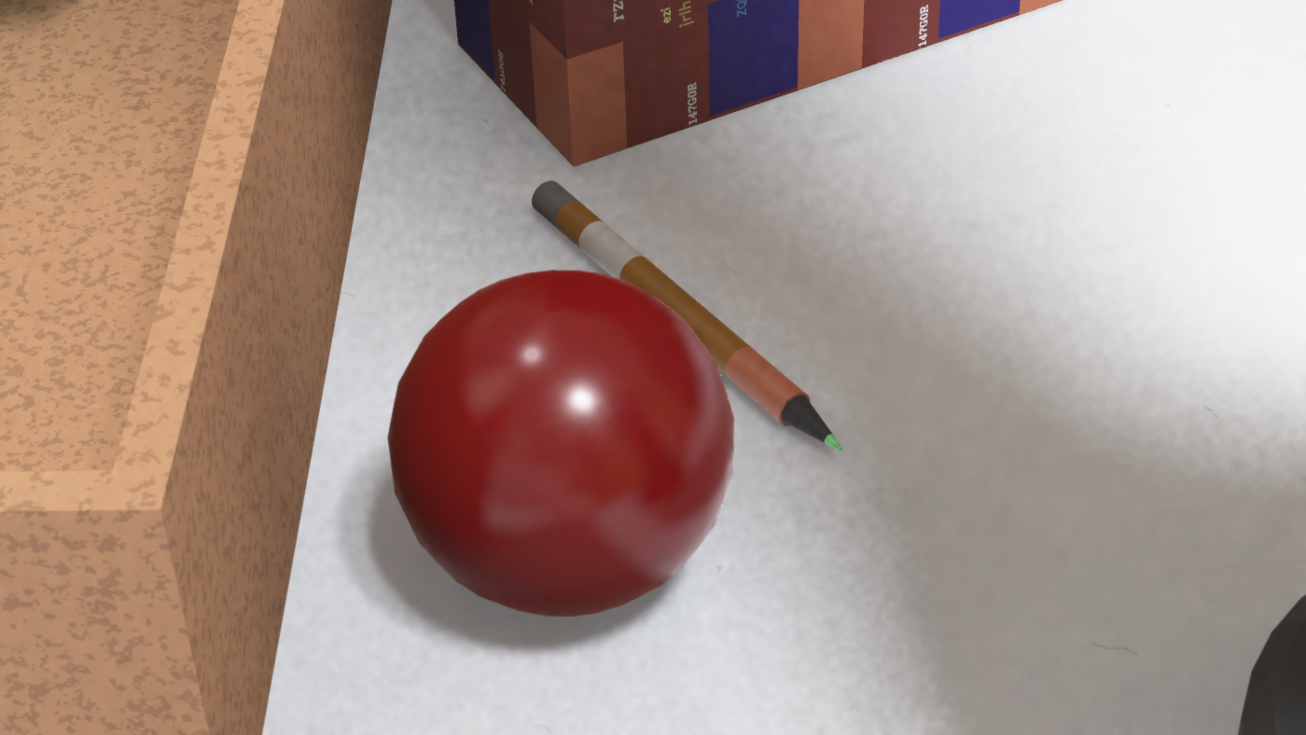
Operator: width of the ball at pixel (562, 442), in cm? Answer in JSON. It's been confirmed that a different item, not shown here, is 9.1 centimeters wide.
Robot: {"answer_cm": 5.5}
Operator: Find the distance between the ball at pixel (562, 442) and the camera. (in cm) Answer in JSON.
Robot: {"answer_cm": 36.7}
